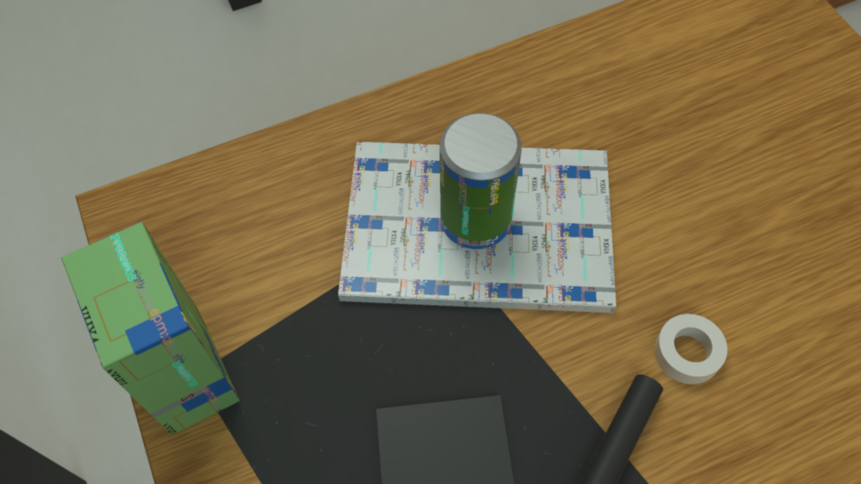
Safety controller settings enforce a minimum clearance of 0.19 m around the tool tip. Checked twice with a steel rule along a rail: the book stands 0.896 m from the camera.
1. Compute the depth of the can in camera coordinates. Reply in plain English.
The depth of the can is 0.785 m.
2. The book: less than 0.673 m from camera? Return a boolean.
false
